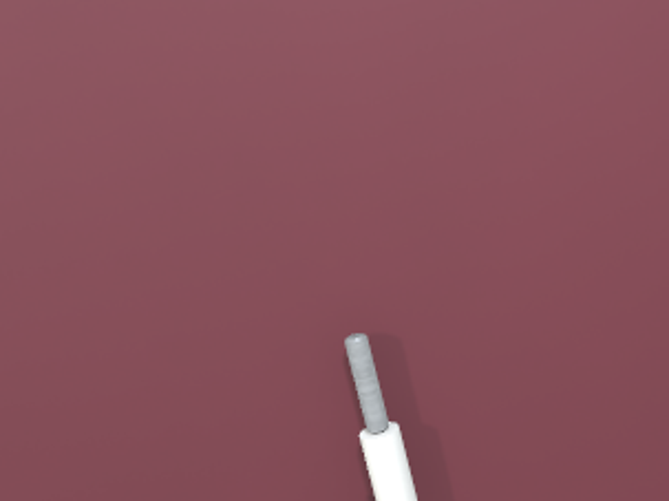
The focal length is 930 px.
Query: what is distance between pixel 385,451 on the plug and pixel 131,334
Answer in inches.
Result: 1.9 inches
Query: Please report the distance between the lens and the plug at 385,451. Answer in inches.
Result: 6.3 inches
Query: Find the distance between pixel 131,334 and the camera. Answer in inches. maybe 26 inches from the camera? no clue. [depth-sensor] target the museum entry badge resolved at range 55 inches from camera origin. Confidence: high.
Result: 6.5 inches
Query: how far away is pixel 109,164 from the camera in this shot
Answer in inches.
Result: 6.3 inches
